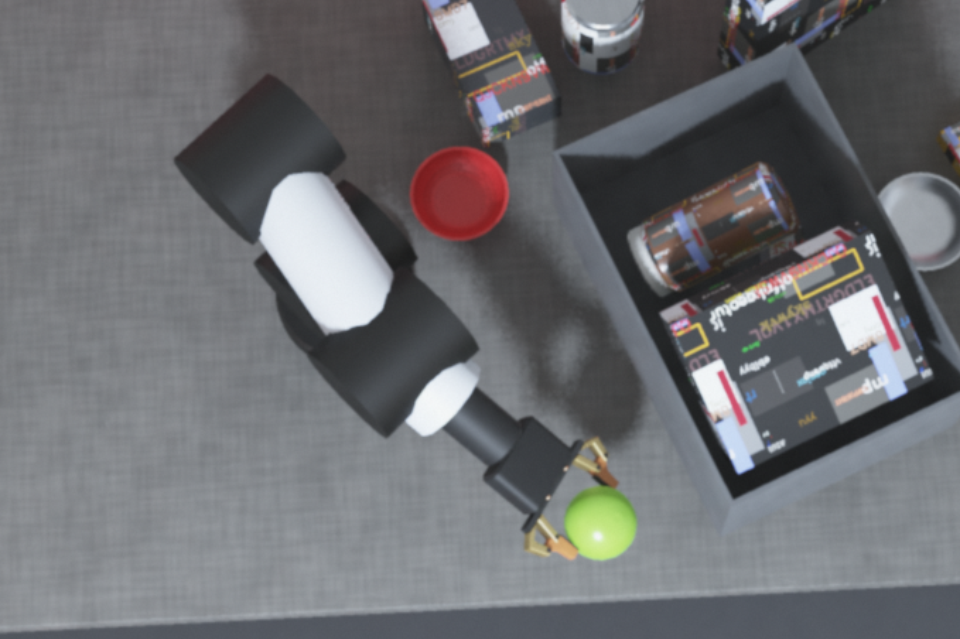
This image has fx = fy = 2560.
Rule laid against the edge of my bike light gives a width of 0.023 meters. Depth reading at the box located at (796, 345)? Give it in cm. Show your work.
Actual span ≈ 20.9 cm
Opposite edges: (696, 394), (898, 296)
Apparent span = √((898 - 696)² + (394 - 296)²) = 225 px
Distance from the camera = focal length · actual span / apparent span = 2560 · 20.9 / 225 = 237.8 cm
